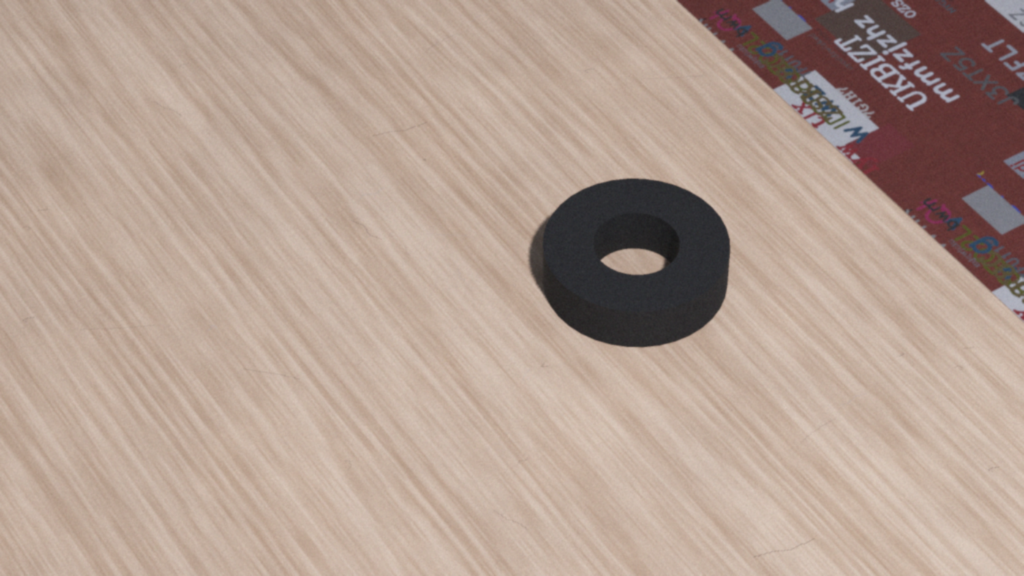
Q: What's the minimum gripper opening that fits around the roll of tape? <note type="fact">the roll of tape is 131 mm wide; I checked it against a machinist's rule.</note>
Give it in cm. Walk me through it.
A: Real size = 13.1 cm (as stated)
So the width is 13.1 cm.
